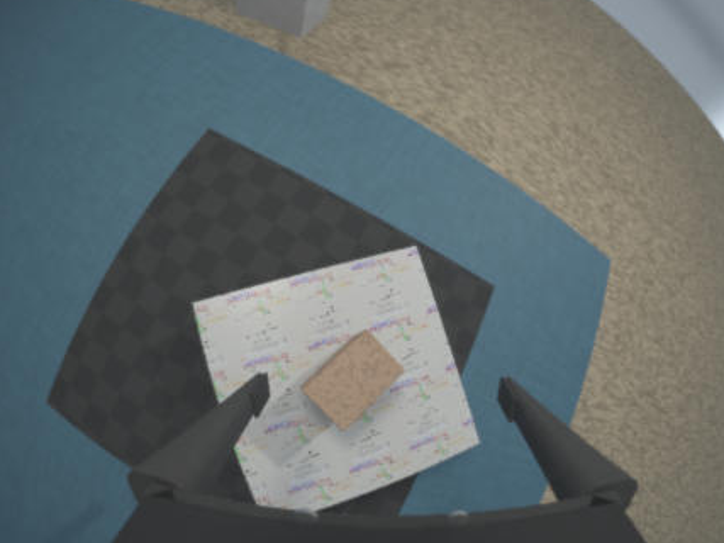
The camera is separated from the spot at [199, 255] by 13 inches.
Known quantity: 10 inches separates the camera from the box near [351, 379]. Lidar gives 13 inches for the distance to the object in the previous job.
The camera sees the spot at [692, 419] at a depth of 64.4 inches.
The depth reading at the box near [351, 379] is 10 inches.
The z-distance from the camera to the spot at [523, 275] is 17.2 inches.
